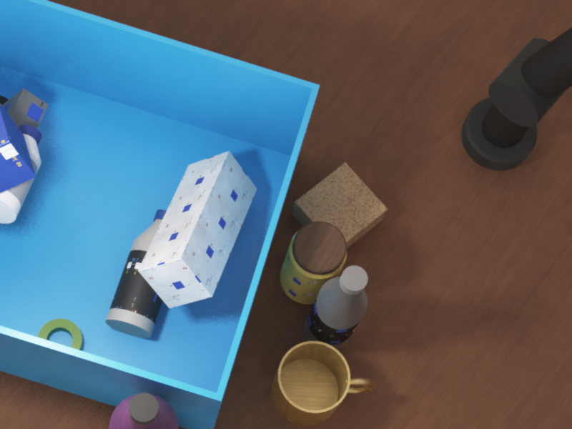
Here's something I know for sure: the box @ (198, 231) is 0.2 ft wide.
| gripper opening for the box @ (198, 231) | 0.2 ft |
